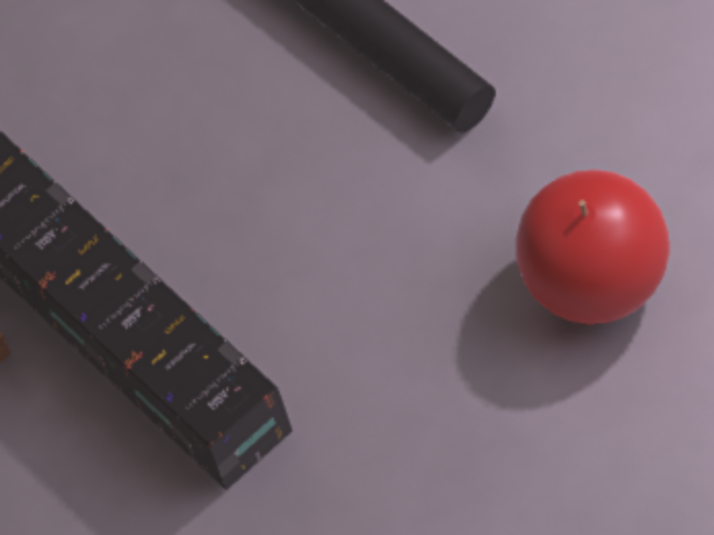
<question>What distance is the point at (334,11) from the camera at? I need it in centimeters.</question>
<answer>~289 centimetres</answer>
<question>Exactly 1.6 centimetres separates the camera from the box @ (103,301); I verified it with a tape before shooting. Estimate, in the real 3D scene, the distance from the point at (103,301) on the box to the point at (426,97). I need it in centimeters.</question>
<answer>~17 centimetres</answer>
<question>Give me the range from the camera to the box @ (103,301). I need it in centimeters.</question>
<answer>About 282 centimetres, going by the photo. Is 1.6 centimetres a typo?</answer>
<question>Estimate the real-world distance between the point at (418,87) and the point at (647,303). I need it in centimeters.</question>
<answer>~14 centimetres</answer>
